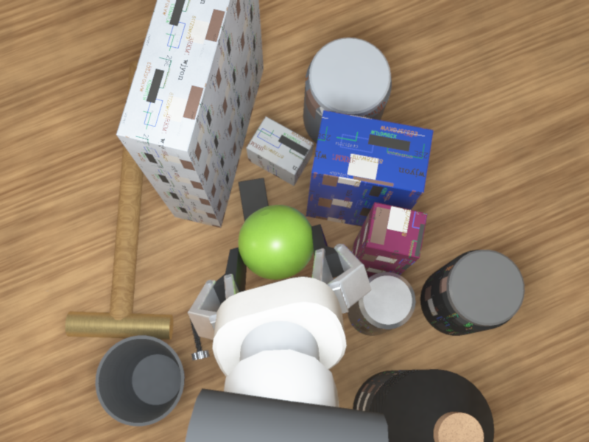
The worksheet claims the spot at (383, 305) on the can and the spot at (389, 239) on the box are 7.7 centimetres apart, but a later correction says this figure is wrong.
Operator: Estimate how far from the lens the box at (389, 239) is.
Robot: The box at (389, 239) sits about 62.2 centimetres away.
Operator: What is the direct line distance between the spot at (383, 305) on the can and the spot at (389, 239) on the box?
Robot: About 8.5 centimetres, straight-line.
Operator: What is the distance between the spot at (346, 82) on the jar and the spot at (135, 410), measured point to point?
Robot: Looks like 39 centimetres.
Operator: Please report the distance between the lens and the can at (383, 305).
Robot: Depth: 68 centimetres.
